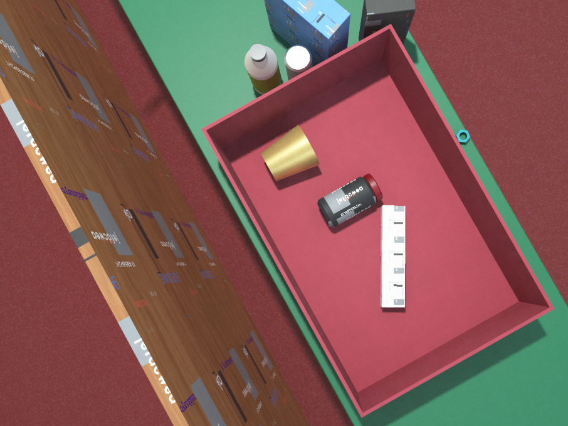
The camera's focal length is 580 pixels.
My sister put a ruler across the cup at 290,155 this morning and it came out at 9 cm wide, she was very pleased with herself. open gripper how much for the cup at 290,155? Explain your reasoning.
True span ≈ 9.0 cm, as given
So the width is 9.0 cm.
